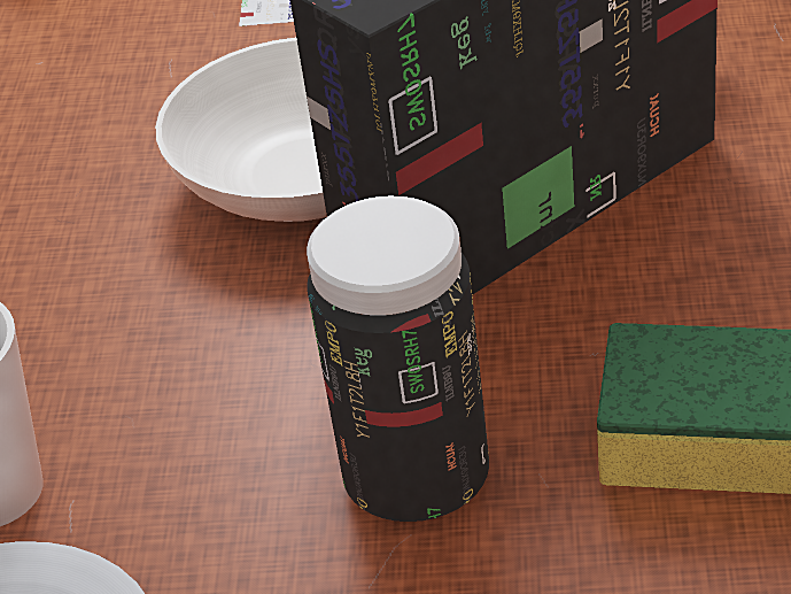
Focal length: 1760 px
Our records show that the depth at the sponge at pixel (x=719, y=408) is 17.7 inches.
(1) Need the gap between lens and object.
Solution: 17.7 inches
